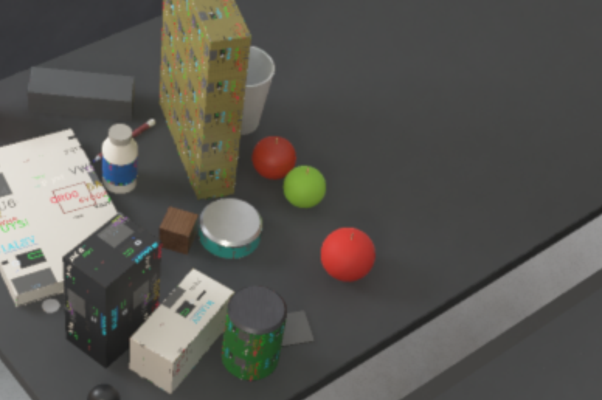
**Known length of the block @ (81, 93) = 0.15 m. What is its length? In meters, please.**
0.15

